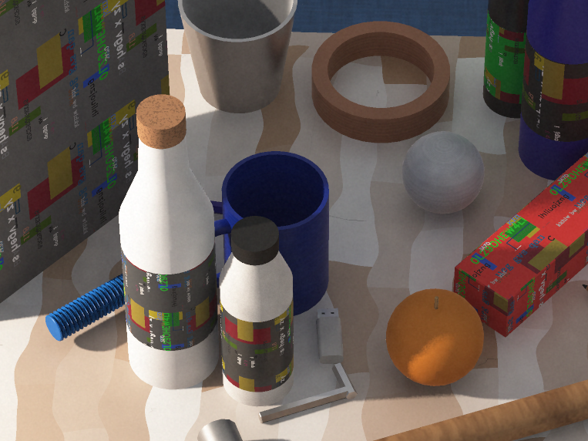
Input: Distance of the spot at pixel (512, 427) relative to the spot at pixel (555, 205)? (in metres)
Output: 0.18 metres
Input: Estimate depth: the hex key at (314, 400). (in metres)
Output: 2.01 metres
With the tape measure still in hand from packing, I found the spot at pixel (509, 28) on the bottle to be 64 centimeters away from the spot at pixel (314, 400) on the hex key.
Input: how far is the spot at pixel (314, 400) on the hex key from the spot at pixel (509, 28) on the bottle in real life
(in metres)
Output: 0.64 metres
